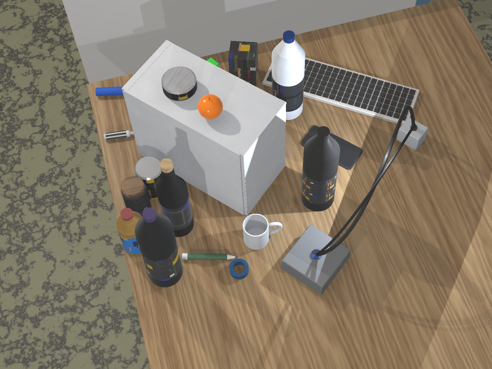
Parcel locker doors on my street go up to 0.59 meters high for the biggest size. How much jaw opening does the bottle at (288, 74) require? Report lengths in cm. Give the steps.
Depth ≈ 212.8 cm
Endpoints: (271, 75), (304, 75)
Span in the image = 304 - 271 = 33 px
Focal length ≈ 800 px
True span = depth · span in the image / focal length = 212.8 · 33 / 800 = 8.8 cm
